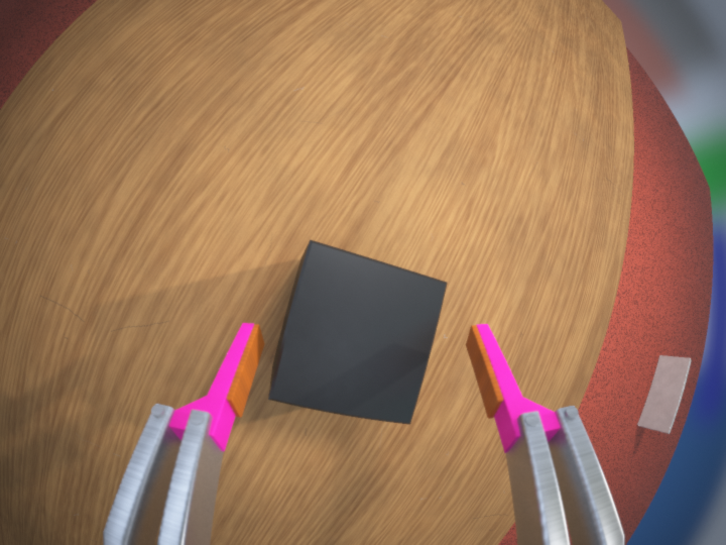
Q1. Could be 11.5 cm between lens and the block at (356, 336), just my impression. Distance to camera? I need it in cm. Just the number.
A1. 11.8

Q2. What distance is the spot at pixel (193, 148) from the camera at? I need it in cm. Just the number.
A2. 16.3

